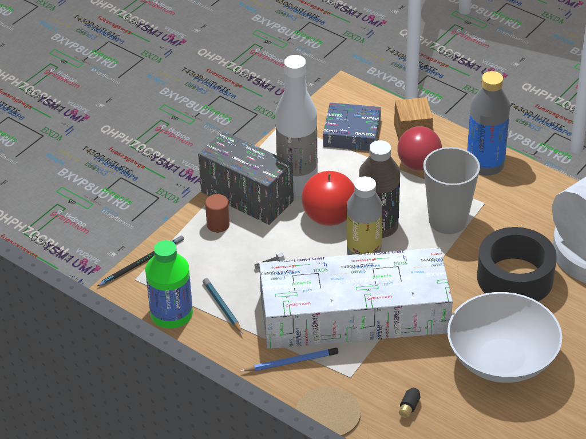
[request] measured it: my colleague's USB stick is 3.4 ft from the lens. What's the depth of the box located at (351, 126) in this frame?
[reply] 8.5 ft
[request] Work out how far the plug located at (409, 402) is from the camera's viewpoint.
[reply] 7.2 ft
